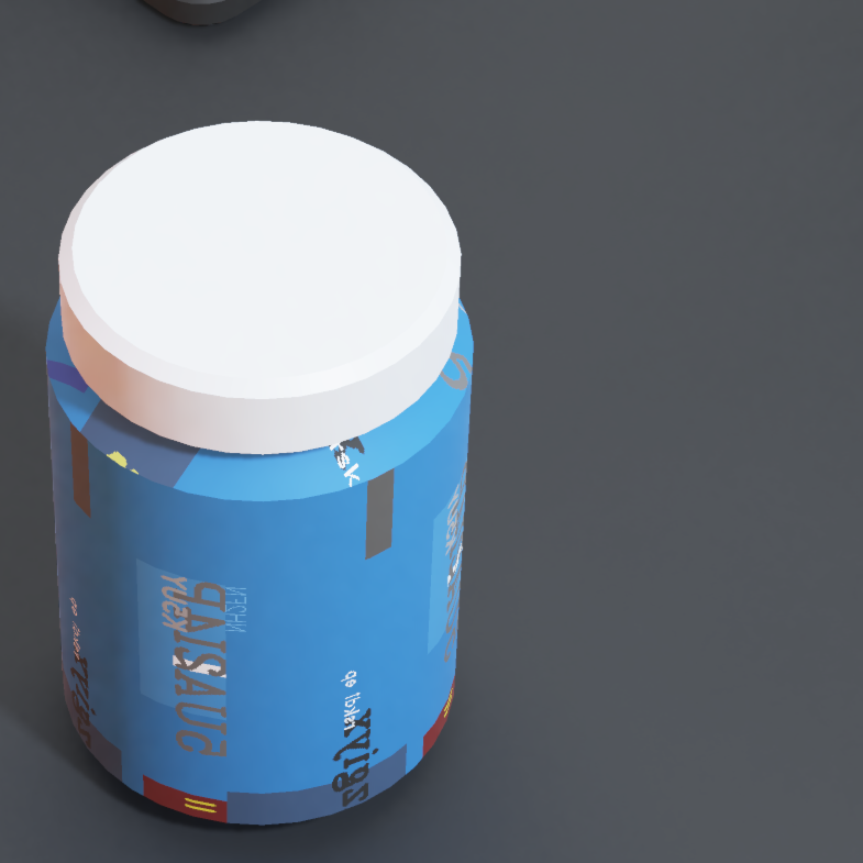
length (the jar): 10.9 centimeters
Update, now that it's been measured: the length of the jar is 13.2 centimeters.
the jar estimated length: 13.2 centimeters
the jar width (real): 7.4 centimeters
